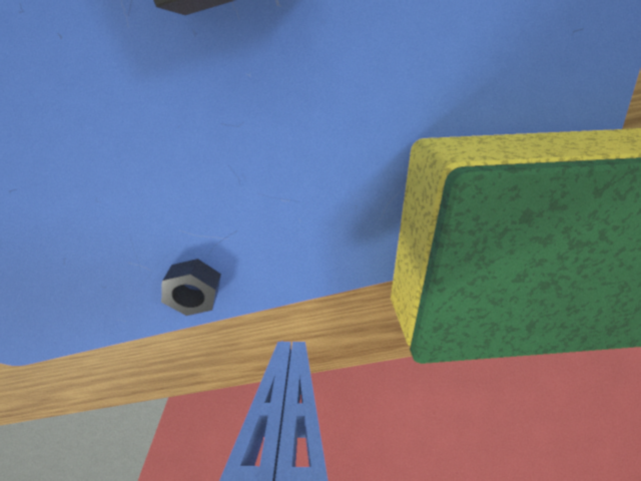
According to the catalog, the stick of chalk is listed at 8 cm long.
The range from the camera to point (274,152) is 9.7 cm.
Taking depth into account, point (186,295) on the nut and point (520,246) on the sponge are 11.9 cm apart.
